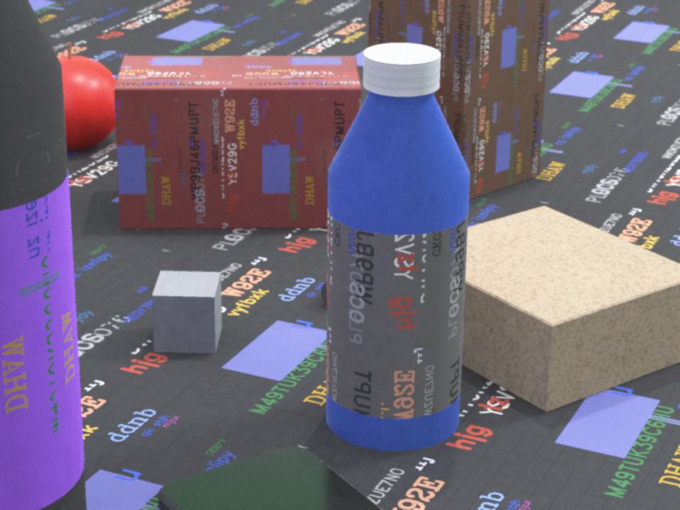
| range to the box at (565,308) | 71.2 cm |
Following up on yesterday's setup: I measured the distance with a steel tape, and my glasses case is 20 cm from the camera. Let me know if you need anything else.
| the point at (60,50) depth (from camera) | 123 cm |
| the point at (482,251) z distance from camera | 77 cm |
